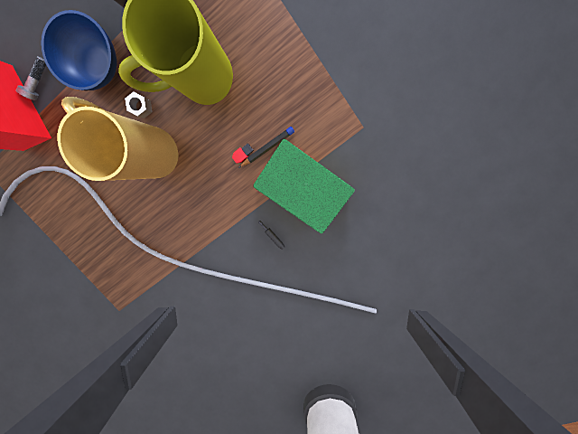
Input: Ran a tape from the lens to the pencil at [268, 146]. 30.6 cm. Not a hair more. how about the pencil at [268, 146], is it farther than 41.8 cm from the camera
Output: No.
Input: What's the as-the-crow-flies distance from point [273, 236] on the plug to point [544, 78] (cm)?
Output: 40.5 cm.
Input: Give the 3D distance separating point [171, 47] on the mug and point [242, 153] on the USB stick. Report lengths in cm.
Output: 14.3 cm.
